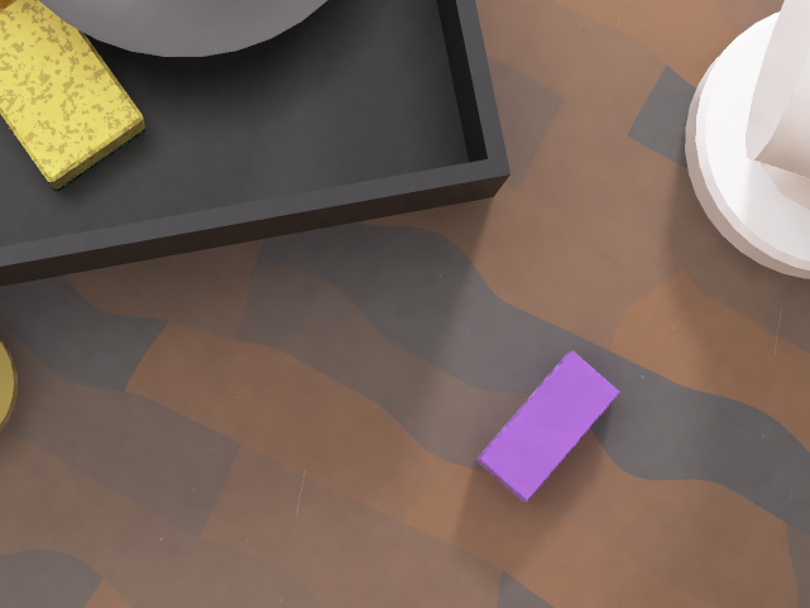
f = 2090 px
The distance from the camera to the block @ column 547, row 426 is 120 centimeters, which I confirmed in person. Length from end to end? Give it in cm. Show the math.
Distance = 120.0 cm (as stated)
Opposite edges: (500, 481), (595, 371)
Apparent size = √((595 − 500)² + (481 − 371)²) = 145 px
Physical size = distance × apparent size / focal length = 120.0 × 145 / 2090 = 8.3 cm
